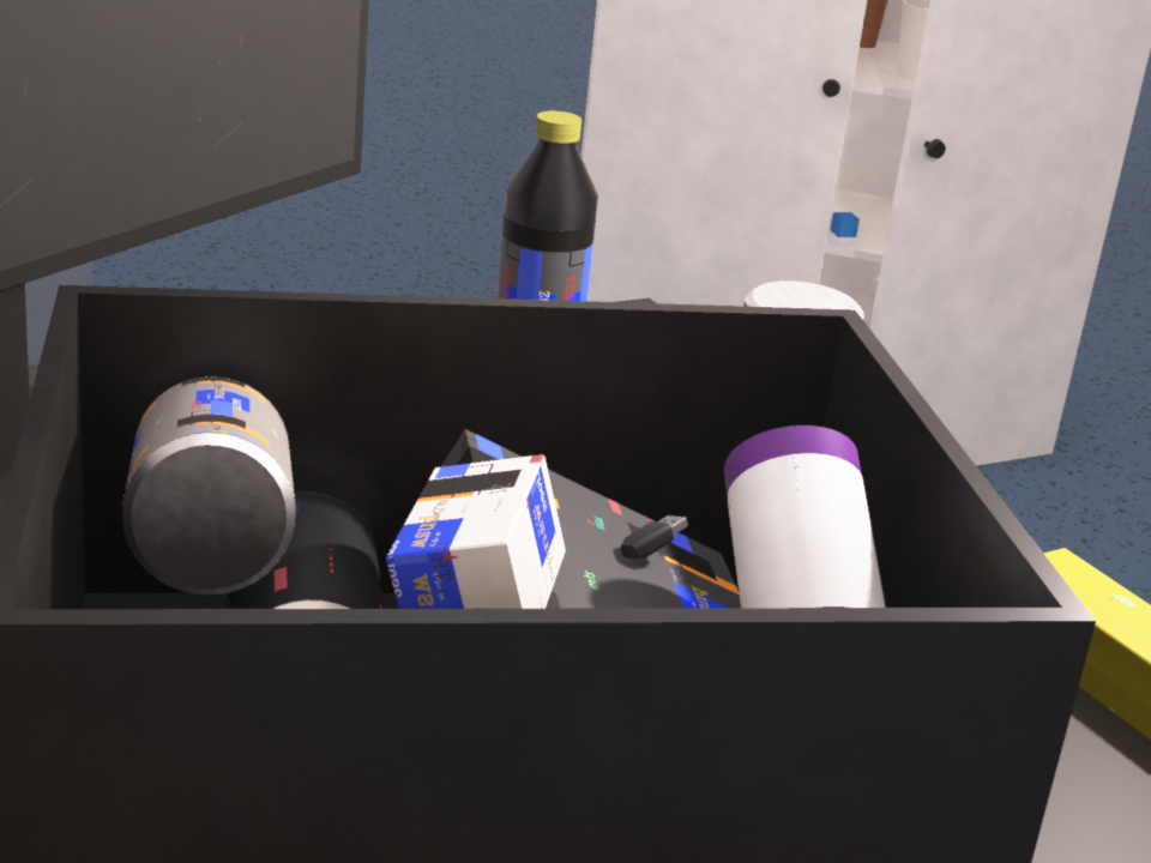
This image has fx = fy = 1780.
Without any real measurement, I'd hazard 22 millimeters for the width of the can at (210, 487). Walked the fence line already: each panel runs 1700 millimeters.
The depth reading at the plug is 818 millimeters.
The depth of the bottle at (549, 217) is 1187 millimeters.
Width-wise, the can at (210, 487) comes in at 70 millimeters.
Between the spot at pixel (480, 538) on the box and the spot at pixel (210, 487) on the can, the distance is 158 millimeters.
